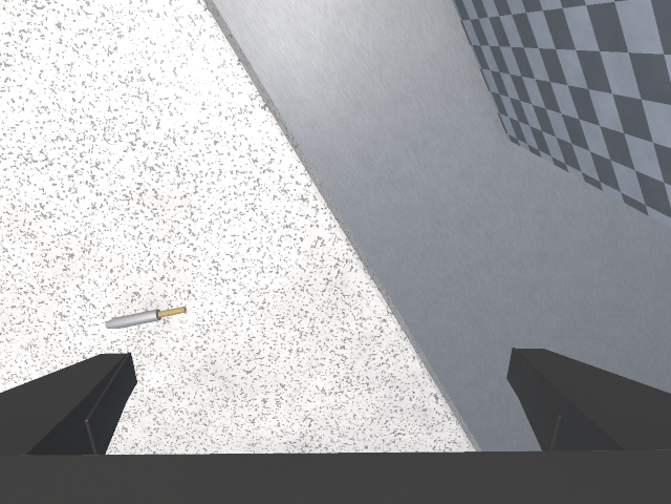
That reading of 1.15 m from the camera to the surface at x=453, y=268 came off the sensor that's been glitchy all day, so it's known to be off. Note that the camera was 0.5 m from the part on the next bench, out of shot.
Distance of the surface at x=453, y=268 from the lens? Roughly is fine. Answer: 1.35 m.
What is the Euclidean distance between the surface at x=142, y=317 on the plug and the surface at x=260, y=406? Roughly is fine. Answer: About 0.11 m.
